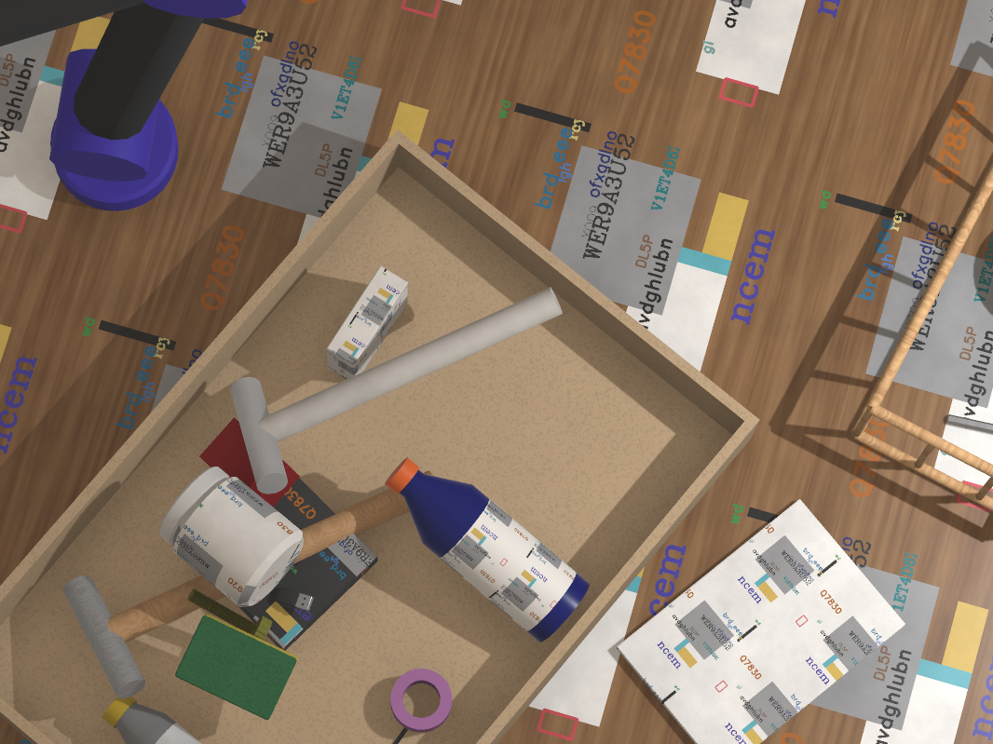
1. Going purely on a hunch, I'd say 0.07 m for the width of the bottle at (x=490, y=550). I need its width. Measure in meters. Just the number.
0.06
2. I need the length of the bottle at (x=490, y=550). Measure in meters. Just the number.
0.19
